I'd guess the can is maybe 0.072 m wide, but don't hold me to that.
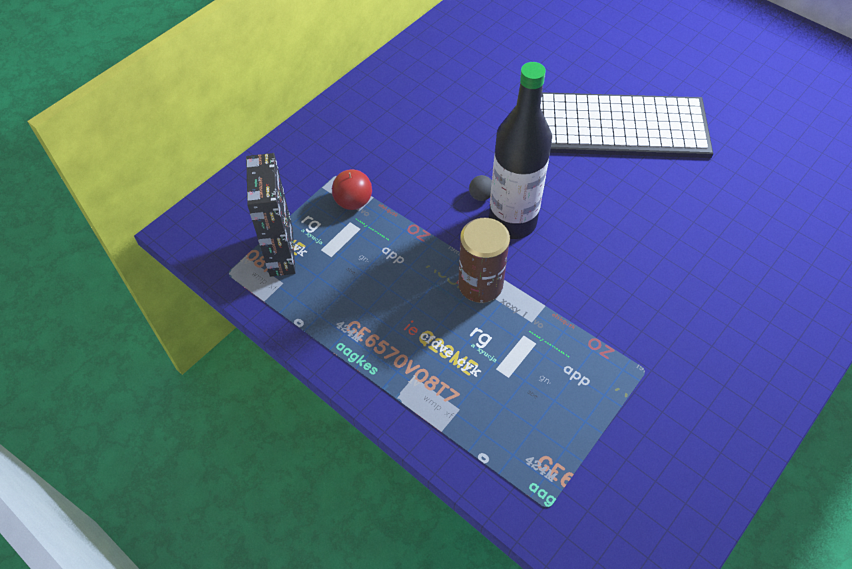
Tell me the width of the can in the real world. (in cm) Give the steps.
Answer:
Distance from the camera ~ 106.8 cm
Edges: (459, 258), (506, 262)
Apparent span = sqrt((506 - 459)**2 + (262 - 258)**2) = 47 px
Focal length ~ 790 px
Physical span = distance from the camera * apparent span / focal length = 106.8 * 47 / 790 = 6.4 cm
